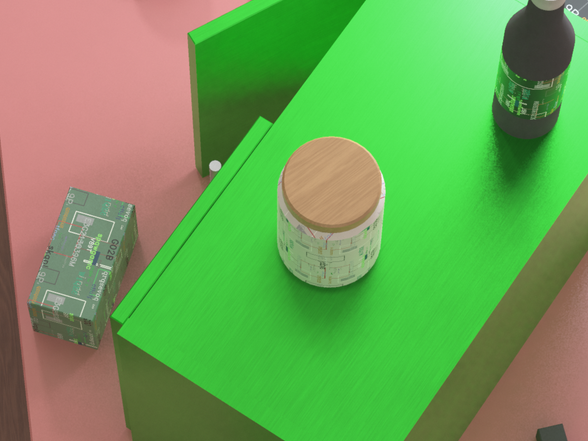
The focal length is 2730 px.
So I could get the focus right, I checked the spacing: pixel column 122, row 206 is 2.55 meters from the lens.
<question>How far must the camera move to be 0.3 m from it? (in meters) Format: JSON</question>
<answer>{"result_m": 2.25}</answer>
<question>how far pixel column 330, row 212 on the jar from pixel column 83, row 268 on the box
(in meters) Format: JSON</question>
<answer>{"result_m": 0.41}</answer>
